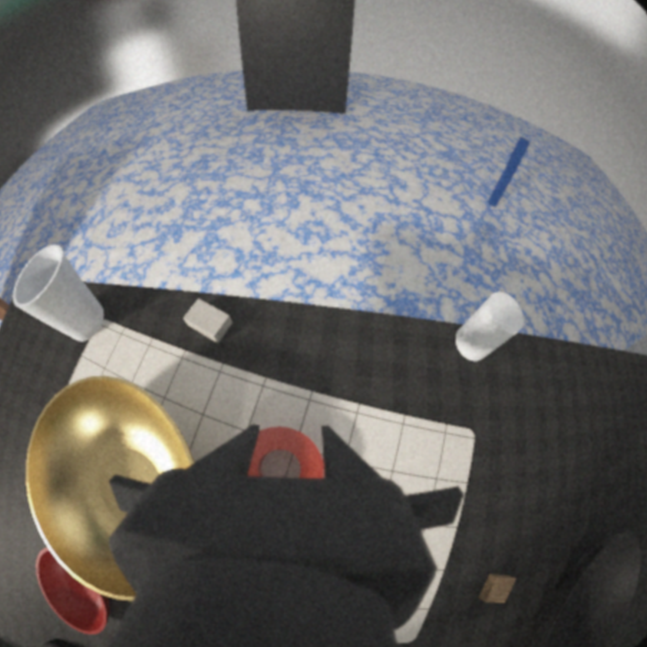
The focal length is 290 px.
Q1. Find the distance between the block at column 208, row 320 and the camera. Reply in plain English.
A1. Depth: 0.25 meters.

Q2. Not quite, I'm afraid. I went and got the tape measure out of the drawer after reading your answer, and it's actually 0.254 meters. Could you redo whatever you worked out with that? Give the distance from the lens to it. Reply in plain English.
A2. 0.254 meters, as you mentioned.

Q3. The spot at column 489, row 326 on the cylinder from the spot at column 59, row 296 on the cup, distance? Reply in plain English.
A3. 0.389 meters

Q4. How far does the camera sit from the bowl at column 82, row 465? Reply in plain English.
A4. That's 0.178 meters.

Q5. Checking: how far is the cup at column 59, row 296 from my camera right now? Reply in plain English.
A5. That's 0.183 meters.

